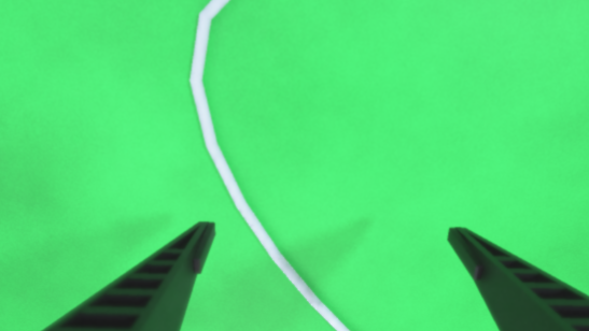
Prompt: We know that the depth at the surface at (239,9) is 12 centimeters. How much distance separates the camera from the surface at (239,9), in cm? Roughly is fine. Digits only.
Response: 12

